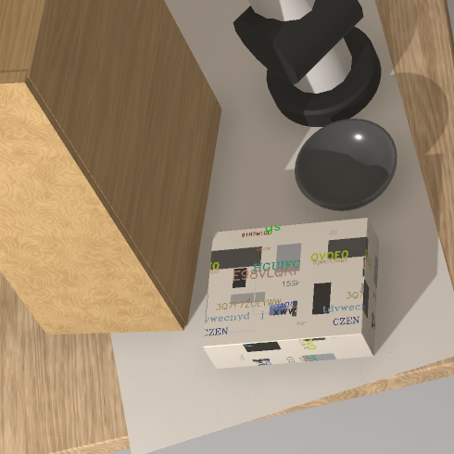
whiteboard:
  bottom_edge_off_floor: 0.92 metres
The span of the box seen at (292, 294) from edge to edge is 0.2 metres.
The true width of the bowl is 0.12 metres.
